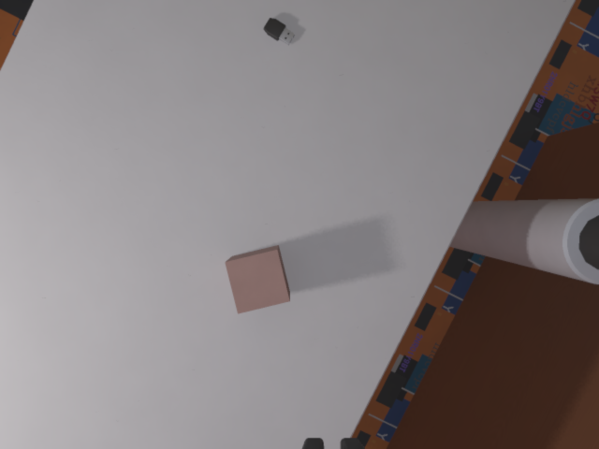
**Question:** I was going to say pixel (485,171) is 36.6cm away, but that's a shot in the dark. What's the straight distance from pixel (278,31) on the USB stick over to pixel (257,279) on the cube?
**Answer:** Roughly 25.2cm.

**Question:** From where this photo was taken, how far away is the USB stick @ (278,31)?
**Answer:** Roughly 45.6cm.

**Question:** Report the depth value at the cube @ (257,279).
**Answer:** Roughly 42.2cm.

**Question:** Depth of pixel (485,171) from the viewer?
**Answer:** Roughly 47.4cm.

